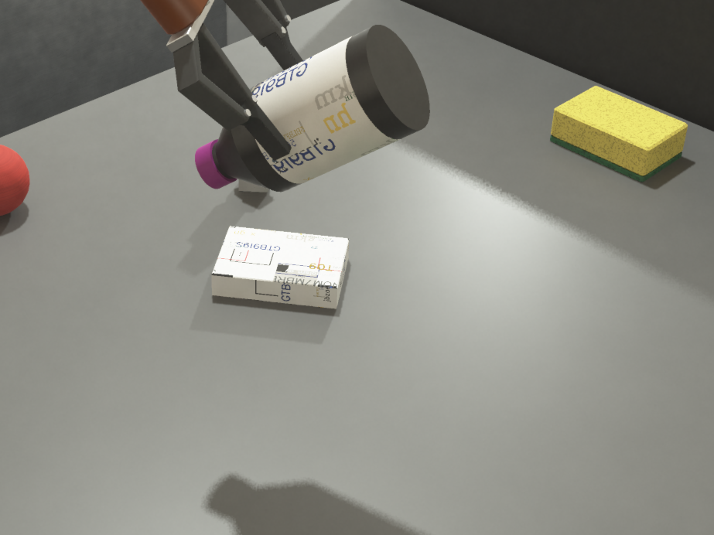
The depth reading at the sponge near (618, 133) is 126 cm.
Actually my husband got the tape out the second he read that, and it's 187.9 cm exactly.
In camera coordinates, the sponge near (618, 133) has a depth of 187.9 cm.
